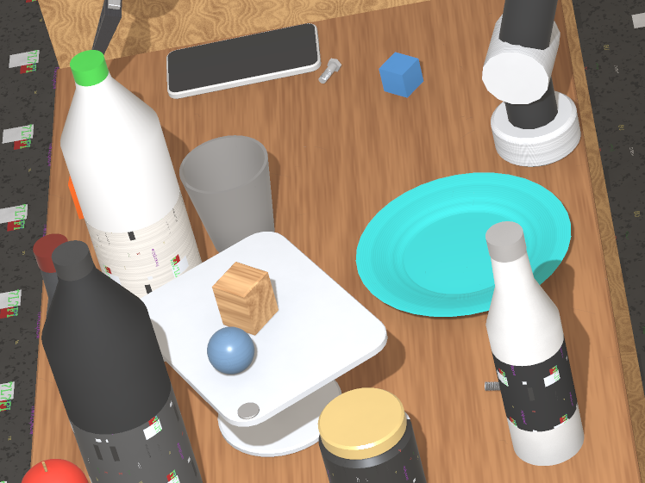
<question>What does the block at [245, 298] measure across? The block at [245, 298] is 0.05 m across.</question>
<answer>0.05 m</answer>
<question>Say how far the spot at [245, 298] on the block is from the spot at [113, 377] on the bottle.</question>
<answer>0.19 m</answer>
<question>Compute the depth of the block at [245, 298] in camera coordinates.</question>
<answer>2.53 m from the camera.</answer>
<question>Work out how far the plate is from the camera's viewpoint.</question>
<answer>Depth: 2.77 m.</answer>
